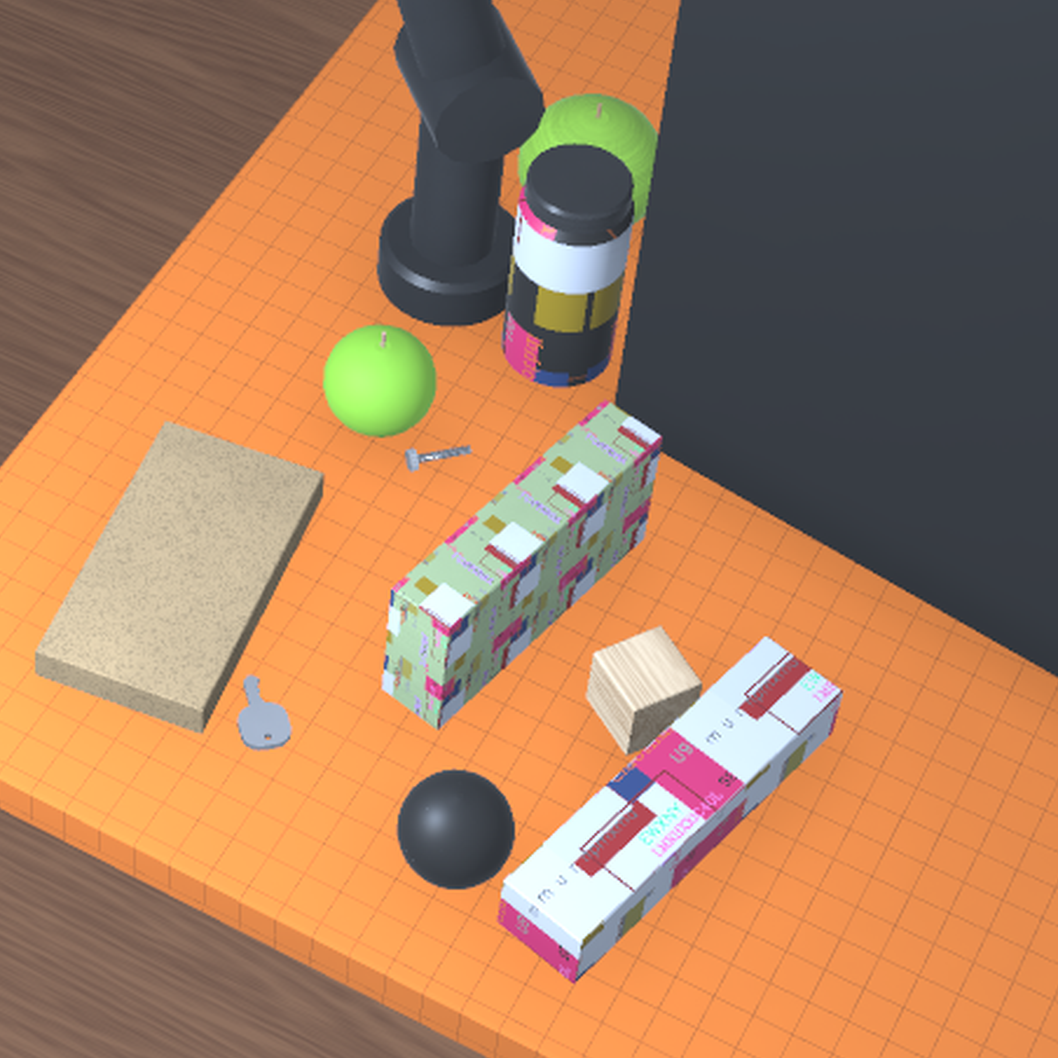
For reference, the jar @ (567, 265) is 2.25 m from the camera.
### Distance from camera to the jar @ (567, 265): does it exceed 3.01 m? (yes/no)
no

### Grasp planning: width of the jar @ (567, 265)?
0.08 m

